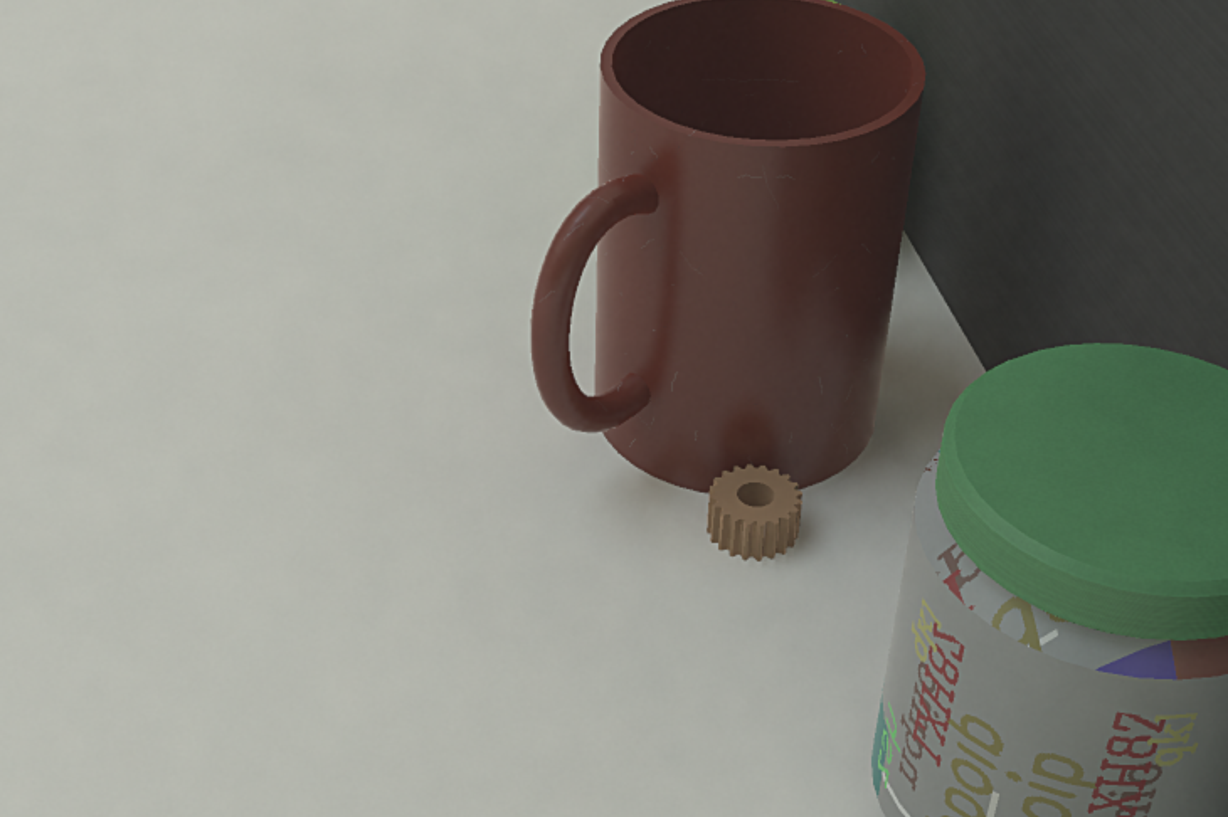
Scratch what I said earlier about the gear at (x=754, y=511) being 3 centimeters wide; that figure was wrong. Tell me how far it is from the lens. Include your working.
True span ≈ 2.4 cm
Edge pixels: (709, 507), (799, 517)
Span in the image = sqrt((799 - 709)^2 + (517 - 507)^2) = 91 px
Focal length ≈ 1830 px
Distance from the camera = focal length * true span / span in the image = 1830 * 2.4 / 91 = 48.3 cm
